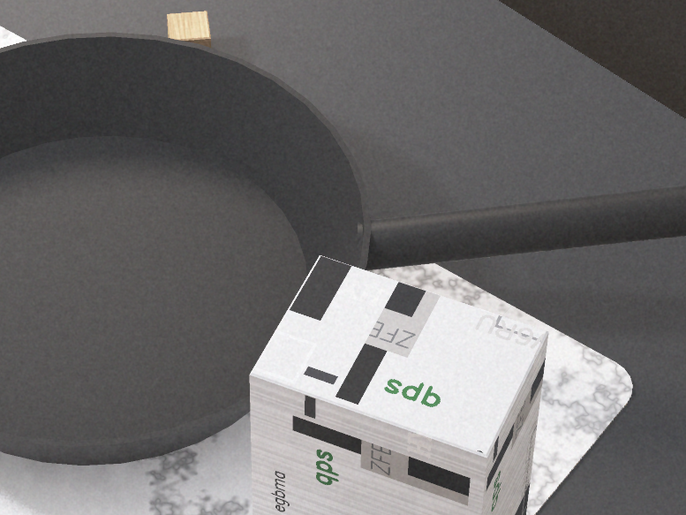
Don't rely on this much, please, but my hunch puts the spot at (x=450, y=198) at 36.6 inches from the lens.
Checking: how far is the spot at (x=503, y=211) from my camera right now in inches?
40.2 inches.
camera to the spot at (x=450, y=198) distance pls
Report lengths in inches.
43.5 inches.
